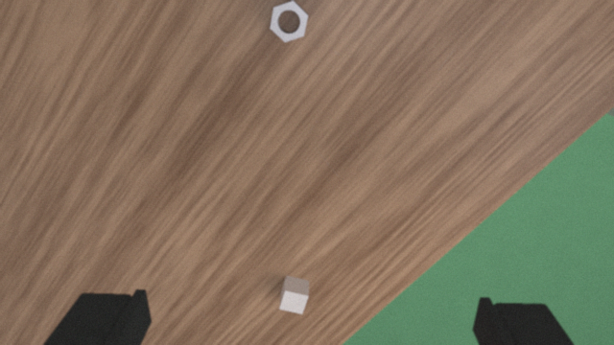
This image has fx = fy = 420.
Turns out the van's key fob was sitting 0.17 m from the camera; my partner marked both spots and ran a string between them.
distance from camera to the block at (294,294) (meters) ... 0.4
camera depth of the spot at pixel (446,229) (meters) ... 0.4
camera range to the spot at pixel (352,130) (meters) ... 0.36
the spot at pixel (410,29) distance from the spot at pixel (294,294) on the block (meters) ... 0.26
